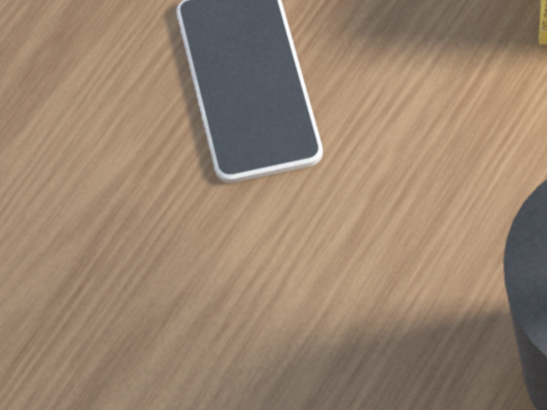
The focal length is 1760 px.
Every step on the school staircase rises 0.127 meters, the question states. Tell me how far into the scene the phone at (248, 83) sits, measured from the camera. ~1.147 meters.
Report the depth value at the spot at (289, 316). ~1.073 meters.
